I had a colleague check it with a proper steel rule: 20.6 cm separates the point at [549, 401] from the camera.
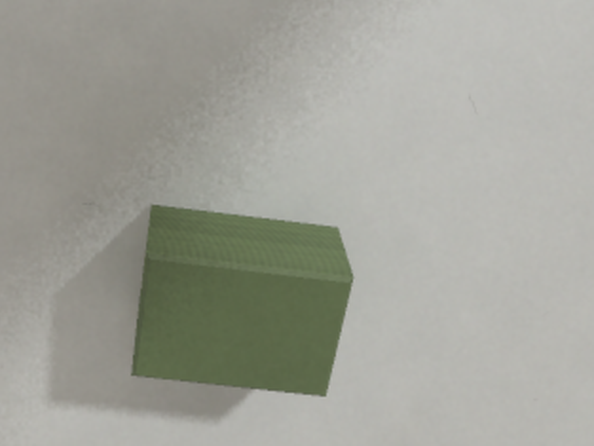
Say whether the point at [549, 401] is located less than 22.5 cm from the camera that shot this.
Yes.

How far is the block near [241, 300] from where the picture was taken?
16.4 cm.

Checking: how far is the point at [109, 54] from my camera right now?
16.6 cm.

